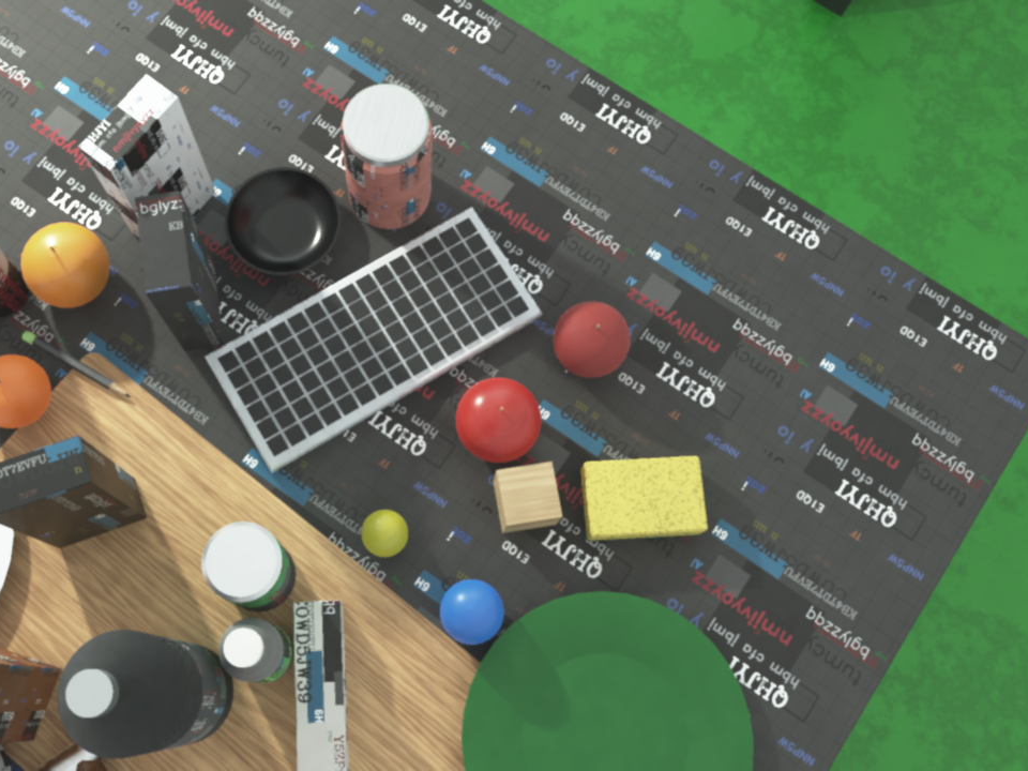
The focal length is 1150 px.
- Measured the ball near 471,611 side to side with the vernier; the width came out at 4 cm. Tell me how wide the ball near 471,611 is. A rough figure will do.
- 4 cm.
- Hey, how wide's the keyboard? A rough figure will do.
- 9 cm.
